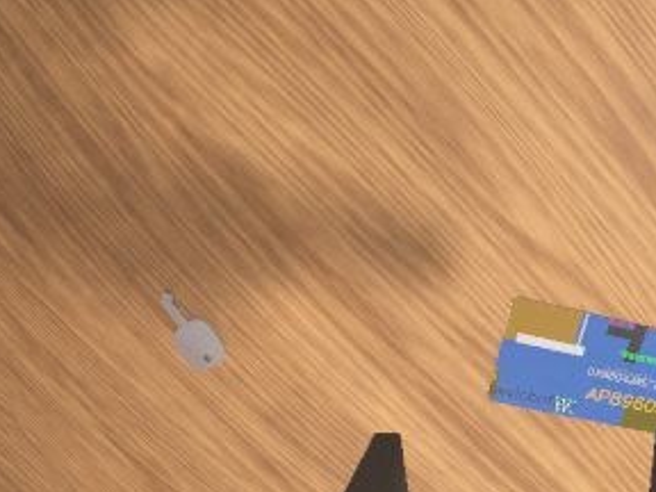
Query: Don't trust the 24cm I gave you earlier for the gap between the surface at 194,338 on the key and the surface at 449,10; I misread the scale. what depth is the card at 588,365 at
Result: roughly 26.5cm
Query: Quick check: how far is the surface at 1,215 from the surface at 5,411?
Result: roughly 13.2cm
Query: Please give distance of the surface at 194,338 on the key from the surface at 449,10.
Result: roughly 19cm
